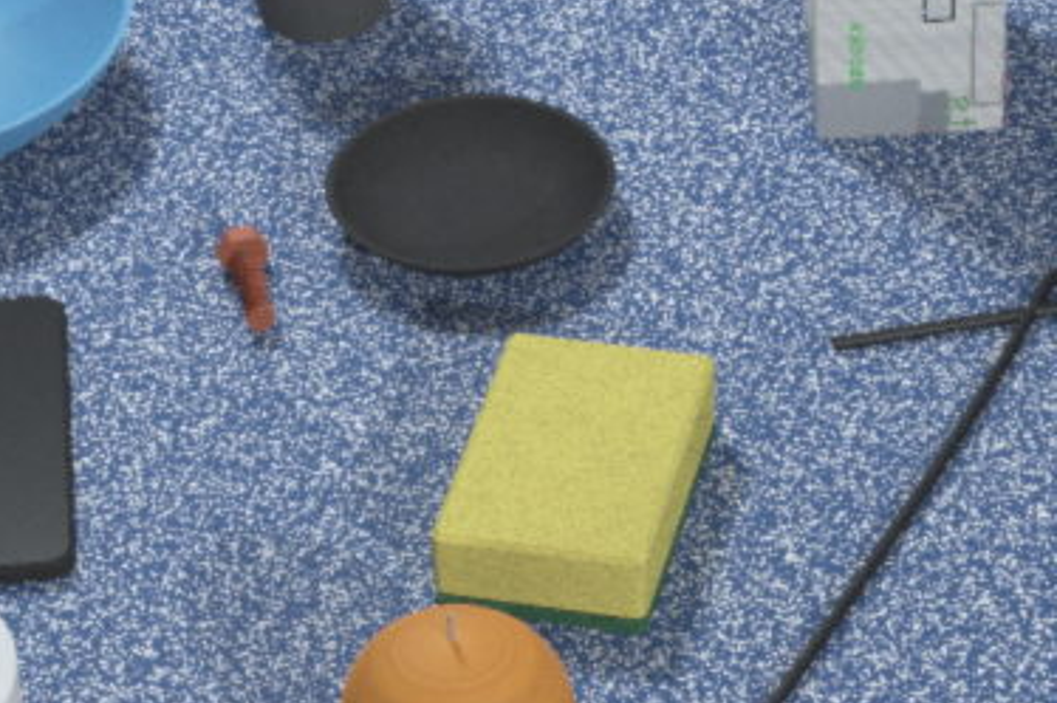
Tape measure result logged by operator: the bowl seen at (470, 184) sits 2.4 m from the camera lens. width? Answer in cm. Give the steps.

Depth ≈ 240.0 cm (your figure)
Edge pixels: (326, 184), (614, 184)
Apparent size = 614 - 326 = 288 px
Focal length ≈ 5630 px
Actual size = depth * apparent size / focal length = 240.0 * 288 / 5630 = 12.3 cm
